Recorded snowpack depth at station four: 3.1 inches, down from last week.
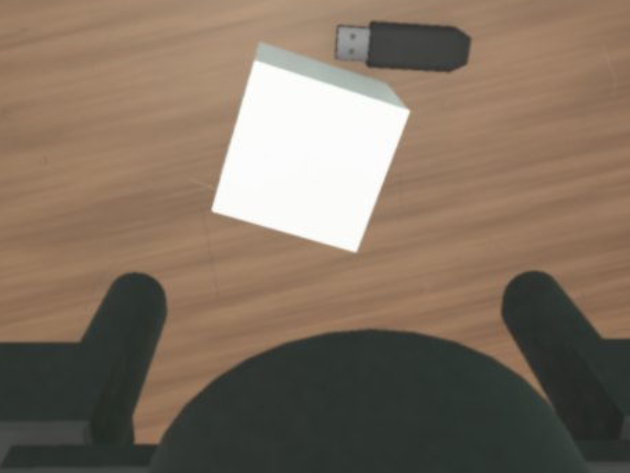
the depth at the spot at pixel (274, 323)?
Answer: Roughly 12.1 inches
